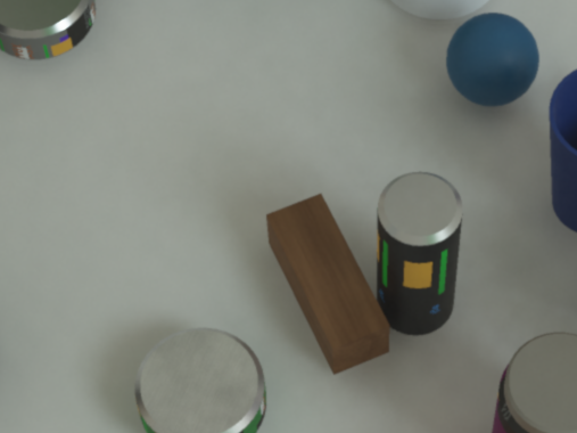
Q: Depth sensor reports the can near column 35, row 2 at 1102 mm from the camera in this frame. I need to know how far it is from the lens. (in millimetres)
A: 1102
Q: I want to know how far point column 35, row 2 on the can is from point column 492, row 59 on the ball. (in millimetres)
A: 282
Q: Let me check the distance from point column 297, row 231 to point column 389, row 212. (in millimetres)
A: 99
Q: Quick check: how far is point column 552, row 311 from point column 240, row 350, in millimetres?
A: 182
